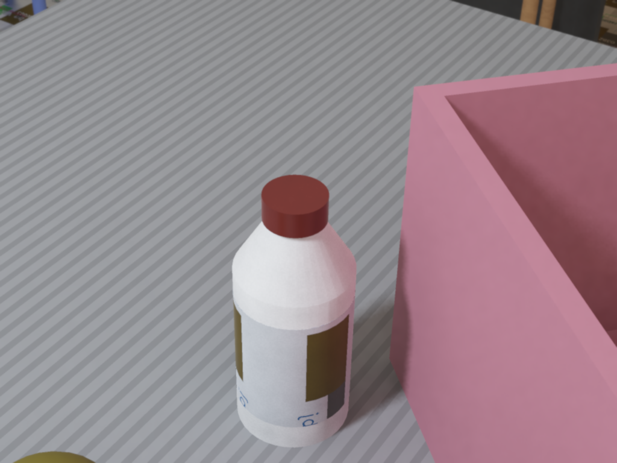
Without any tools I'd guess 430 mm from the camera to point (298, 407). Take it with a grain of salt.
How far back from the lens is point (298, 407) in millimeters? 502 mm
